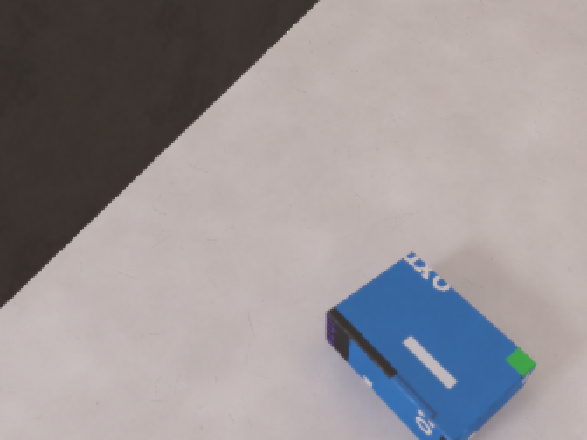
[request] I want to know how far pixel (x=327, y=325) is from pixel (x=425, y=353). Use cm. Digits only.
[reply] 4.3
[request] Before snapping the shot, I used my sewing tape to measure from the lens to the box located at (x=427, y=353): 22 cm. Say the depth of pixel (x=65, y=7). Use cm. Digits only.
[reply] 68.5
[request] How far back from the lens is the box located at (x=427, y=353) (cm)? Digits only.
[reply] 22
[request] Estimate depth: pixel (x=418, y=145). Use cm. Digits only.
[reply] 32.7
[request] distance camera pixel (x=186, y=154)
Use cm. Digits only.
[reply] 32.7
